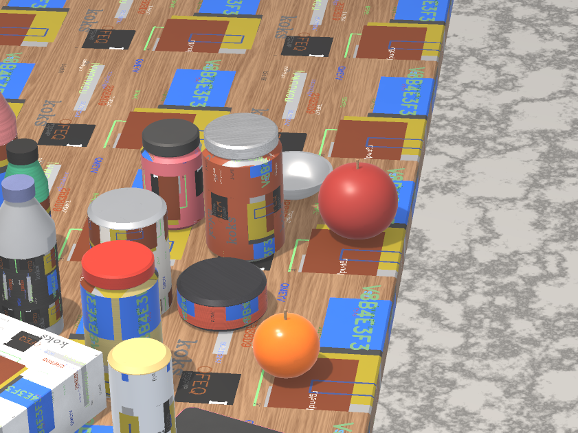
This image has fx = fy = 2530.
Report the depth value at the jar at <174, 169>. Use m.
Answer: About 2.48 m
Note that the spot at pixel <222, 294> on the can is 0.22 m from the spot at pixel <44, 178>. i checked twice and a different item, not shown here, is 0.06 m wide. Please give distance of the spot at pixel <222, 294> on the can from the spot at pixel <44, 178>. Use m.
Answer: 0.22 m
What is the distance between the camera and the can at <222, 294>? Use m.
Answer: About 2.41 m
